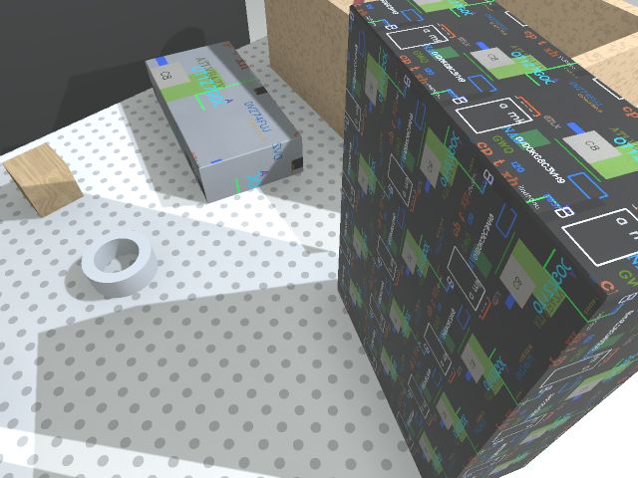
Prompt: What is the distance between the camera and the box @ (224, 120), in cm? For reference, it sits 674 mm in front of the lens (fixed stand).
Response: 67.4 centimetres

